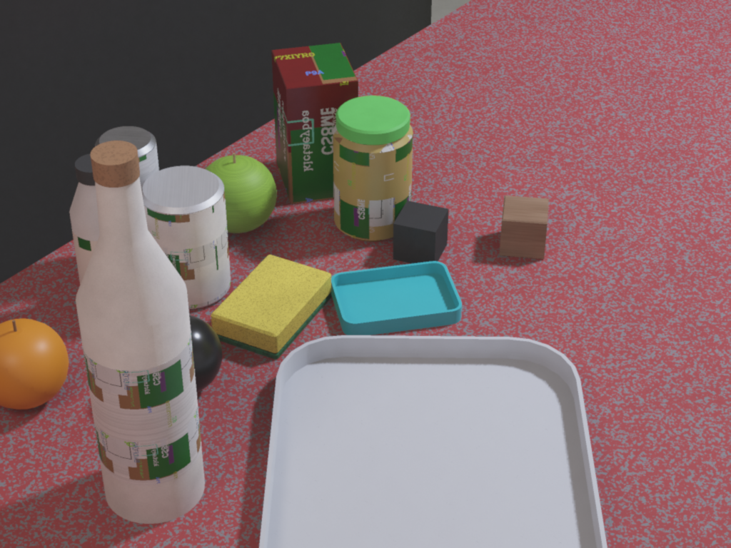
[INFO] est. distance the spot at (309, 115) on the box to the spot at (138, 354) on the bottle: 44.7 centimetres
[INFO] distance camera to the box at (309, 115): 135 centimetres
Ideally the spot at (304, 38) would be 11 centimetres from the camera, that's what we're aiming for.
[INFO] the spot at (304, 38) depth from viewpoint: 197.3 centimetres
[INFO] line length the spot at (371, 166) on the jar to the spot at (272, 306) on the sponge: 16.7 centimetres
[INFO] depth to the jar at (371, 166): 129.7 centimetres
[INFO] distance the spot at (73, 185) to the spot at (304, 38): 43.1 centimetres
